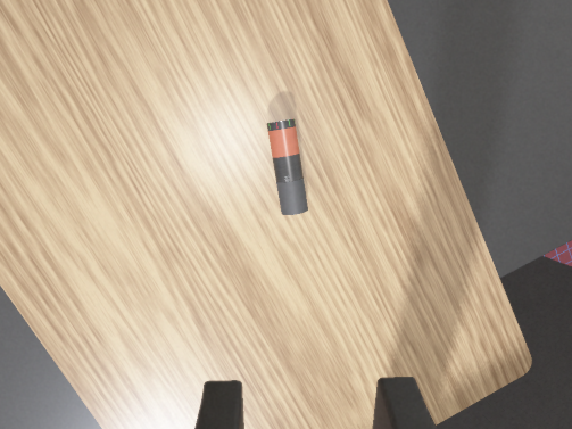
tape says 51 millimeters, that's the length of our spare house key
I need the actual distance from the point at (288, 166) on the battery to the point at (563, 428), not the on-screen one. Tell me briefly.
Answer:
Straight-line distance, the point at (288, 166) on the battery to the point at (563, 428): 577 millimeters.
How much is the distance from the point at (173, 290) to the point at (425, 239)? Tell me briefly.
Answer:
Measured point to point, the point at (173, 290) and the point at (425, 239) are 213 millimeters apart.
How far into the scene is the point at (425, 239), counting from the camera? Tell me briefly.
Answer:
The z-distance from the camera to the point at (425, 239) is 391 millimeters.
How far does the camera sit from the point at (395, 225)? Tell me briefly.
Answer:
The range from the camera to the point at (395, 225) is 384 millimeters.
